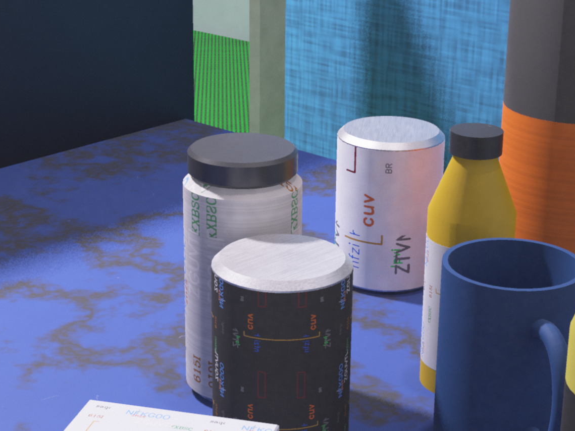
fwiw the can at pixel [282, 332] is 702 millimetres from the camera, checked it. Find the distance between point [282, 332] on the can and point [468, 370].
roughly 103 millimetres
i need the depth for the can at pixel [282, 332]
702 millimetres
